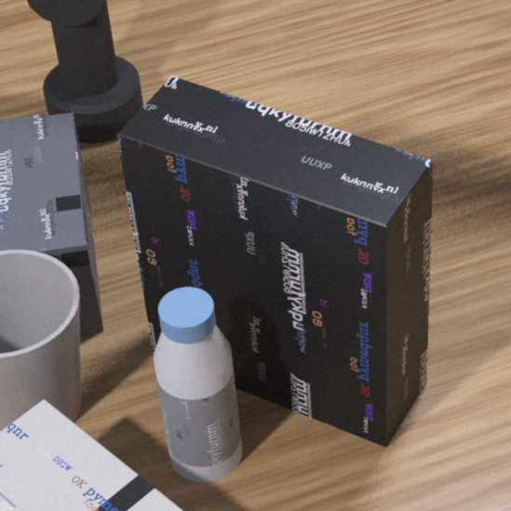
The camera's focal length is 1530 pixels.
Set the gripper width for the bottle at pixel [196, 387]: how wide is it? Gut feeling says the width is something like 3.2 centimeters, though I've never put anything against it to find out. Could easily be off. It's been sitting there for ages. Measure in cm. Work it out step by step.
Depth ≈ 86.4 cm
Endpoints: (158, 390), (233, 378)
Span in pixels = √((233 − 158)² + (390 − 378)²) = 76 px
Actual span = depth × span in pixels ÷ focal length = 86.4 × 76 ÷ 1530 = 4.3 cm
